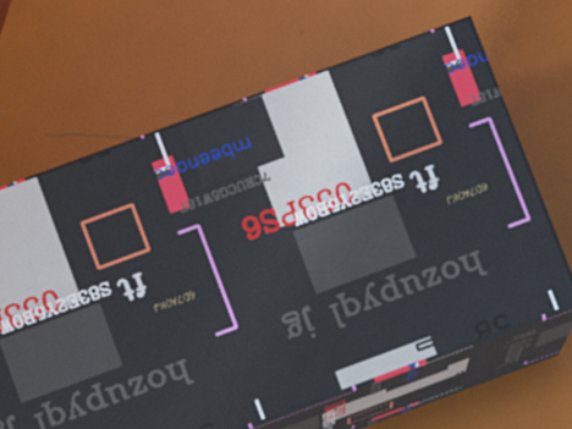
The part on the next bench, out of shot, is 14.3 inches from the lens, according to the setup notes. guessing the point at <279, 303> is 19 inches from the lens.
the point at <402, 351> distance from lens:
24.4 inches
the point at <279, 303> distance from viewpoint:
24.4 inches
